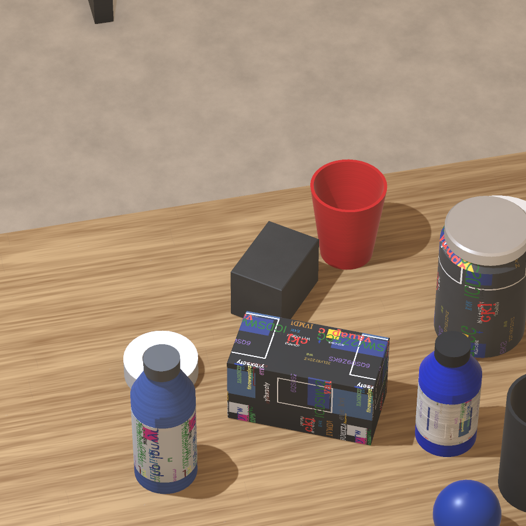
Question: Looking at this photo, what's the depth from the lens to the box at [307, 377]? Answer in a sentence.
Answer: It's roughly 7 feet from the lens.

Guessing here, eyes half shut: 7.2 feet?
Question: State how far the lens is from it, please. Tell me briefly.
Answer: 7 feet.

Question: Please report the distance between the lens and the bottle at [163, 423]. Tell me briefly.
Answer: Roughly 6.7 feet.

